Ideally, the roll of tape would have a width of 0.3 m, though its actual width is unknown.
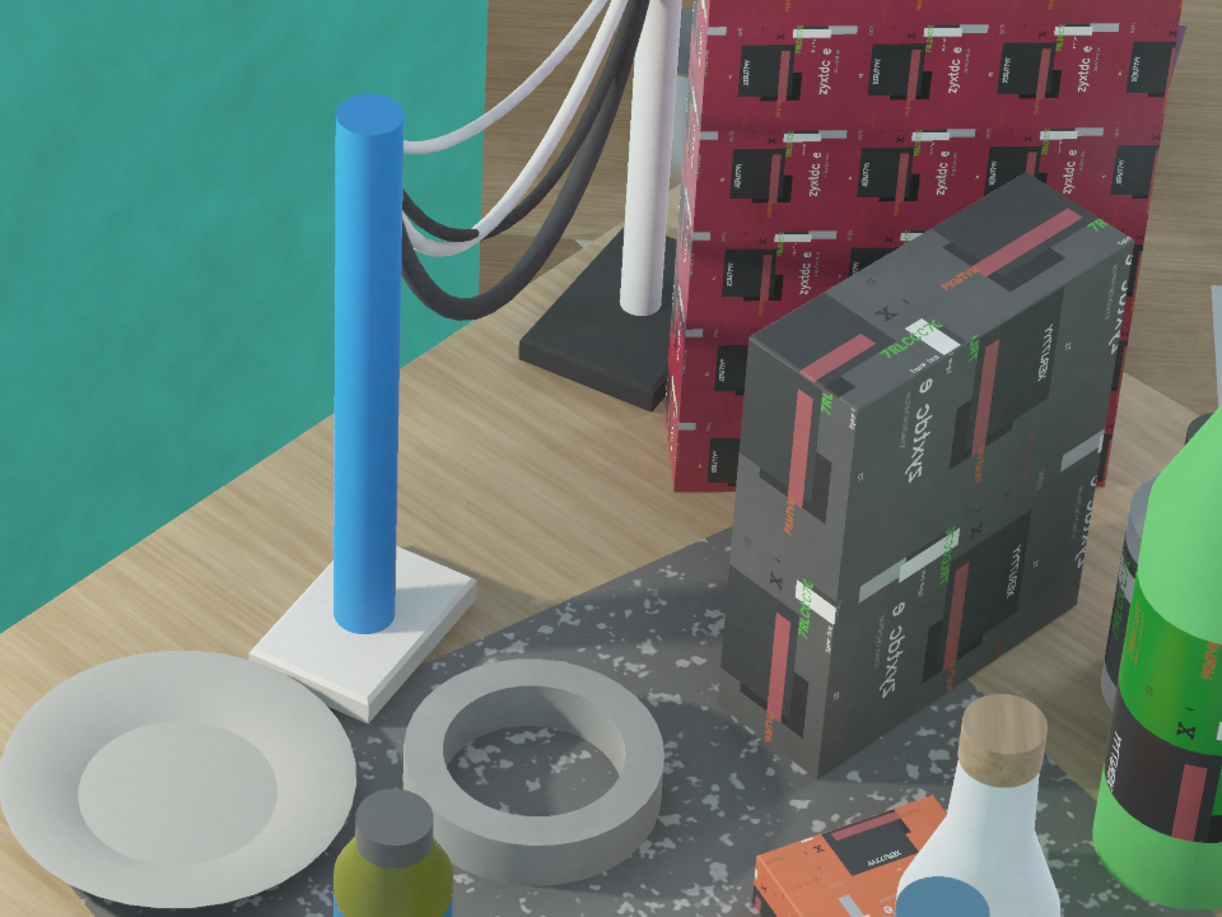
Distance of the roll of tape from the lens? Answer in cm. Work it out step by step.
Real size ≈ 10.7 cm
Opposite edges: (404, 772), (662, 772)
Apparent size = 662 - 404 = 258 px
Focal length ≈ 4450 px
Distance = focal length * real size / apparent size = 4450 * 10.7 / 258 = 184.6 cm
